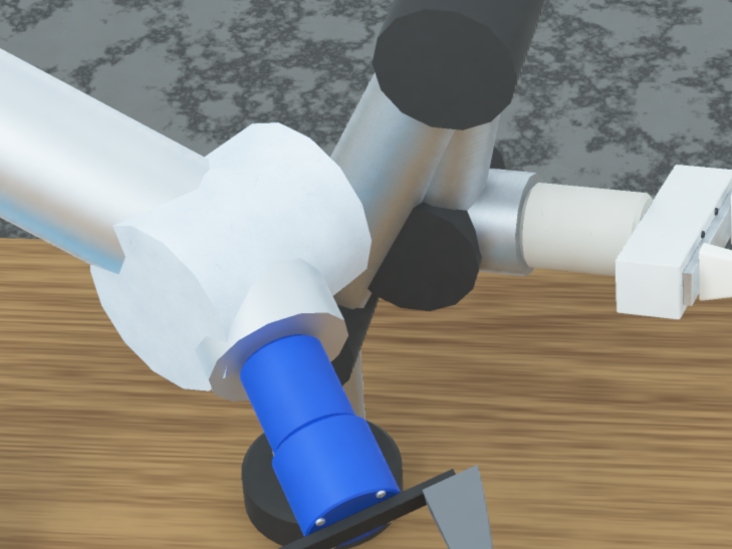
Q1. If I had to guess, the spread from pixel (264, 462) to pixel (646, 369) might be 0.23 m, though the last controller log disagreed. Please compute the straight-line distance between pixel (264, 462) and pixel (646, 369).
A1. Approx. 0.31 m.

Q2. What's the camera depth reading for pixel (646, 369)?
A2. Approx. 1.93 m.

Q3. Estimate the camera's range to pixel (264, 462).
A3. Approx. 1.82 m.

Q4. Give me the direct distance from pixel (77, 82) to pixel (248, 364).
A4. Approx. 2.51 m.

